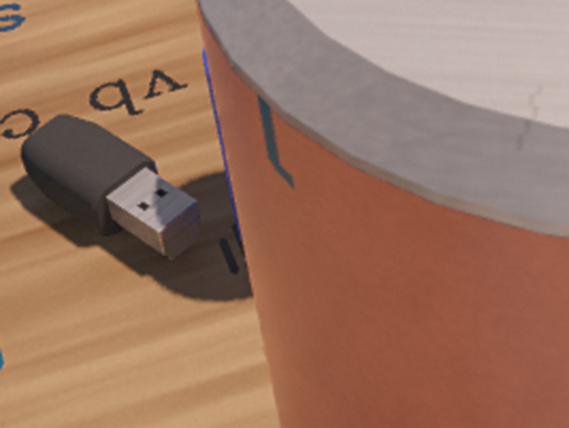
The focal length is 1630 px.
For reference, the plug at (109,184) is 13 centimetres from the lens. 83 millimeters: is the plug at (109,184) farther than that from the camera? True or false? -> true
